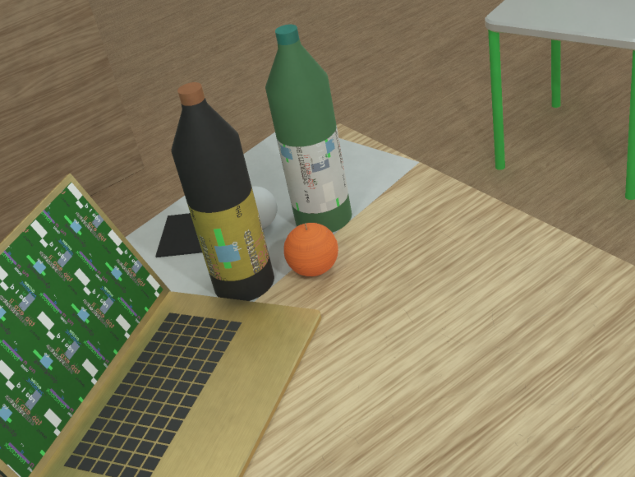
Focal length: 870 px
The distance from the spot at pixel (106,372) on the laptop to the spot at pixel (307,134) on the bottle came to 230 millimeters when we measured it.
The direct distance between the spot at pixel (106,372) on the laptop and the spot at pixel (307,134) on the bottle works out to 230 millimeters.
